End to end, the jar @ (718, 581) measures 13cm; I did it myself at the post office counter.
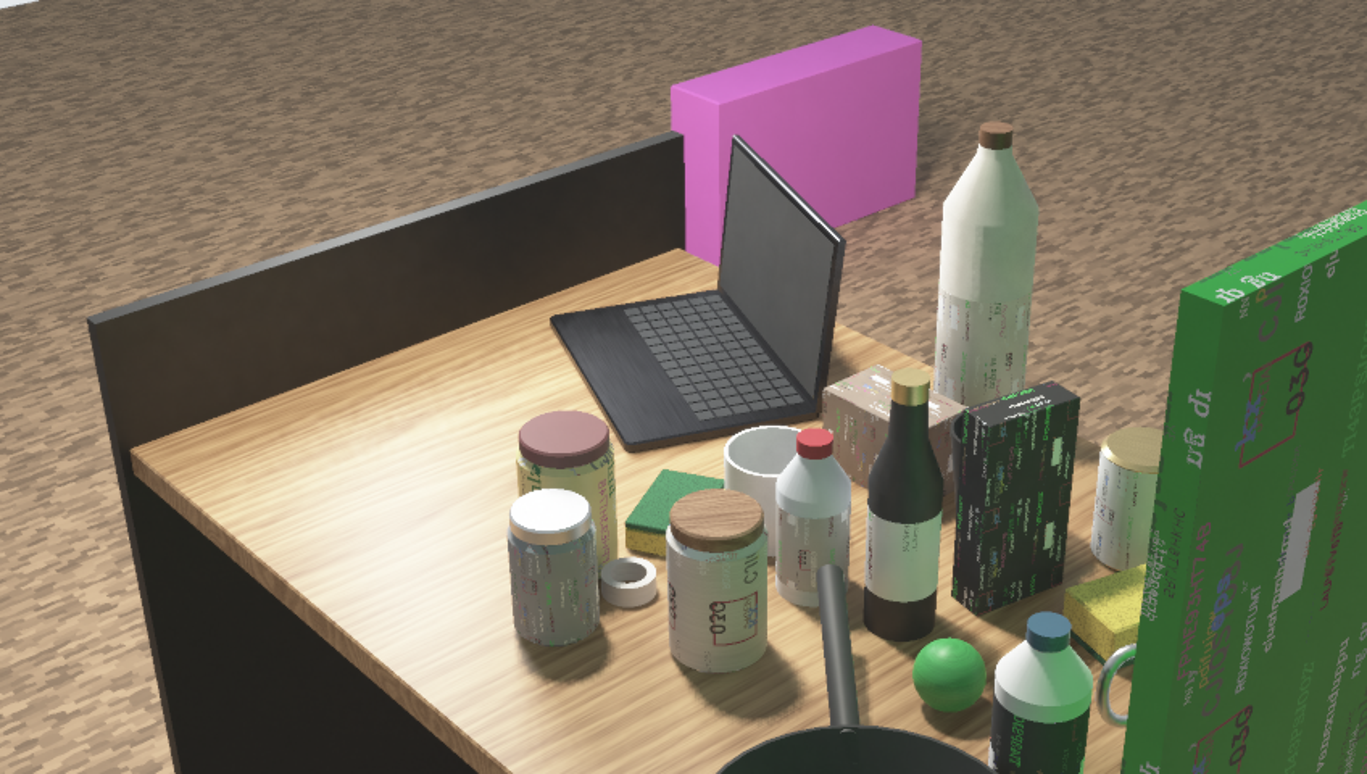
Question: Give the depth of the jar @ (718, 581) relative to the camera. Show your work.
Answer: True span = 13.0 cm (from the question)
Edge pixels: (716, 489), (716, 673)
Span in the image = 673 - 489 = 184 px
Focal length ≈ 1830 px
Distance = focal length × true span / span in the image = 1830 × 13.0 / 184 = 129.3 cm
